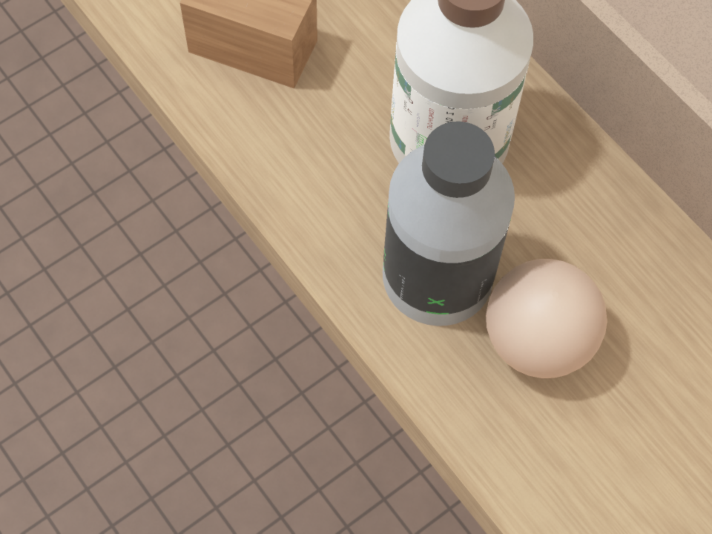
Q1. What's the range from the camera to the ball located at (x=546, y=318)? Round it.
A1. ~61 cm

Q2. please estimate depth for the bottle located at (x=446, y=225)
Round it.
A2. ~58 cm

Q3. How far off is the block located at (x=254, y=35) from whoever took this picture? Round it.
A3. ~69 cm

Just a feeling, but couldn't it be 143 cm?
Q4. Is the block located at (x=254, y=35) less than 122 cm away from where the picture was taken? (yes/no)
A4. Yes

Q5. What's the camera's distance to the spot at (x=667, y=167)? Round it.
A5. ~69 cm

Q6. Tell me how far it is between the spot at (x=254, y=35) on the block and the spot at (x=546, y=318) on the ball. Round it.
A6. ~22 cm

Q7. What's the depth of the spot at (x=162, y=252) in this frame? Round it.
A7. ~164 cm

